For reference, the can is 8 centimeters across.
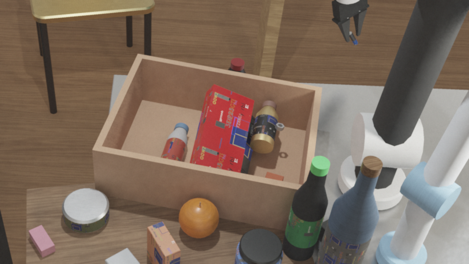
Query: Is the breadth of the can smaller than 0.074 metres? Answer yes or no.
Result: No
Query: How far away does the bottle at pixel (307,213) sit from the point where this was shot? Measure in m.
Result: That's 1.074 metres.
